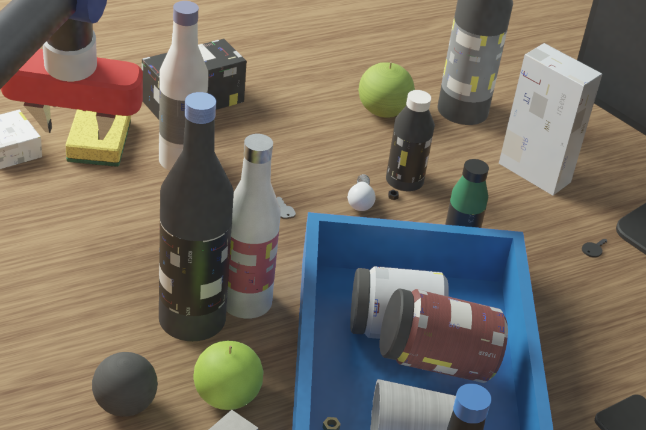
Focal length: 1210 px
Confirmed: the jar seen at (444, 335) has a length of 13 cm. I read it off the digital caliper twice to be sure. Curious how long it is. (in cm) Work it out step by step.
Physical span ≈ 13.0 cm (from the question)
No estimate is needed, so the answer is 13.0 cm.
